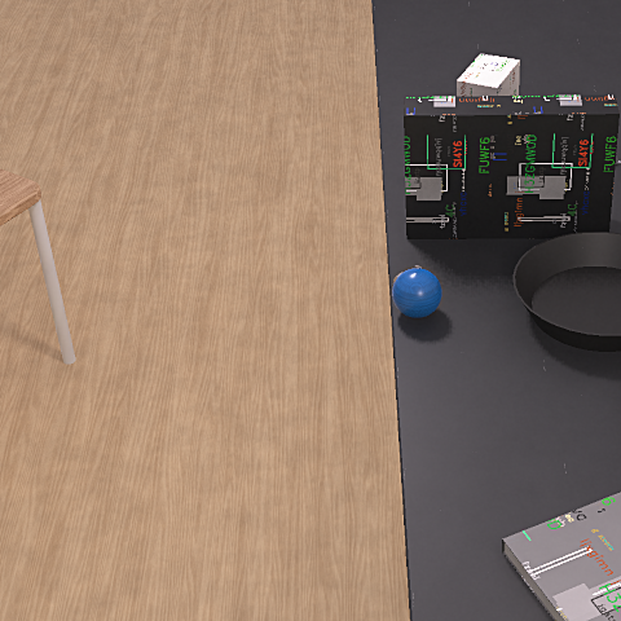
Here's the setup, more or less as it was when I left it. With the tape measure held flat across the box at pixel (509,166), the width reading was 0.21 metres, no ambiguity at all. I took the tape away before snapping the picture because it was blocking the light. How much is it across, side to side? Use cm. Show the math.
Actual size ≈ 21.0 cm (as stated)
No estimate is needed, so the answer is 21.0 cm.
